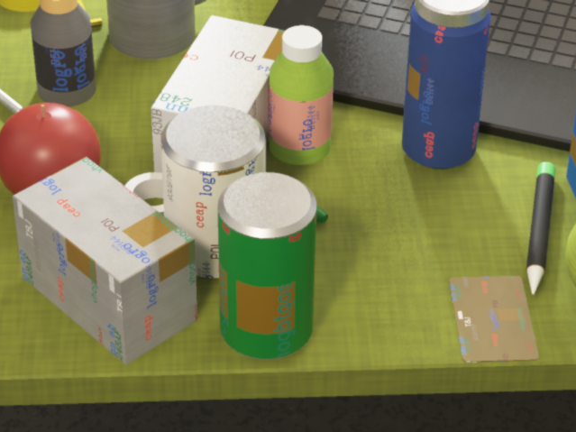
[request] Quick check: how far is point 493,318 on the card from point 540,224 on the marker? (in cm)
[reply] 9.9 cm
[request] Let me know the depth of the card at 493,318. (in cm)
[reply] 122.3 cm
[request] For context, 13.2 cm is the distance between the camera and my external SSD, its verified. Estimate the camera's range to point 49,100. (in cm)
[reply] 140.6 cm
